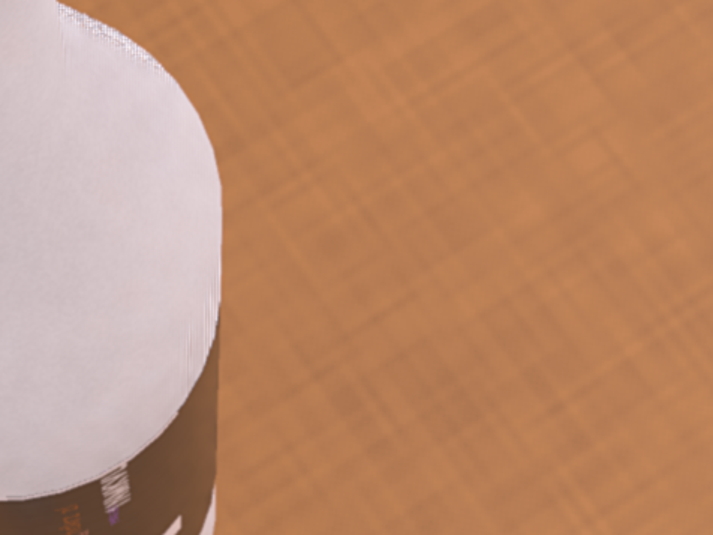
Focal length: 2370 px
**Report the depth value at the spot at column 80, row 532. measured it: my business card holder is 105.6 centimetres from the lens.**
Around 43 centimetres

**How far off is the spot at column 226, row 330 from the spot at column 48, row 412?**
Around 20.7 centimetres

